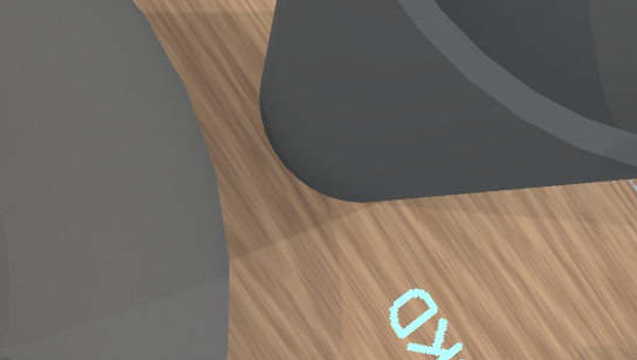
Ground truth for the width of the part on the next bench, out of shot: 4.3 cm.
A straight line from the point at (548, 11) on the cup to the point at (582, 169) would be 7 cm long.
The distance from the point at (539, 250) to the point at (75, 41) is 12 cm.
